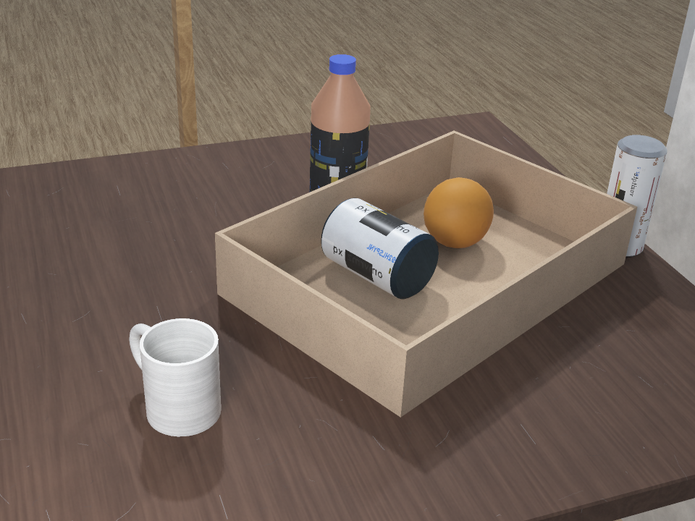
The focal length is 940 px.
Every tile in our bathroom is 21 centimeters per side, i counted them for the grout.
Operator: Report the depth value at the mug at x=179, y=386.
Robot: 77.7 centimeters
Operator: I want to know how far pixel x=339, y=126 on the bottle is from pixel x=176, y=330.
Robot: 35.6 centimeters
